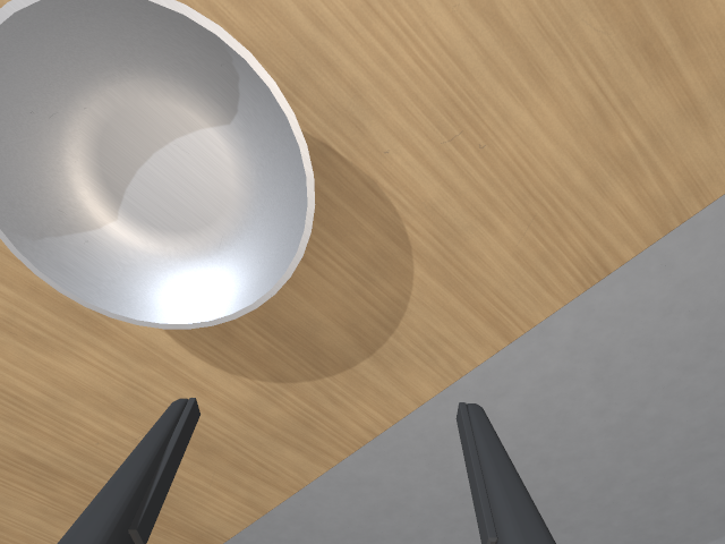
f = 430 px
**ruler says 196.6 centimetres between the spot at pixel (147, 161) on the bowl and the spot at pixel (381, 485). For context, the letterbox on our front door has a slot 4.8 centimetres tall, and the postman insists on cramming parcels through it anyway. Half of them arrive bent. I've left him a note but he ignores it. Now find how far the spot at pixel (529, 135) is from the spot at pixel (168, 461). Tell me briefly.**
23.6 centimetres

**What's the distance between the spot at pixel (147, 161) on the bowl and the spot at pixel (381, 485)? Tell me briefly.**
196.6 centimetres

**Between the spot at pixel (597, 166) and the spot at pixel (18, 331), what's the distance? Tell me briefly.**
I get 40.9 centimetres.

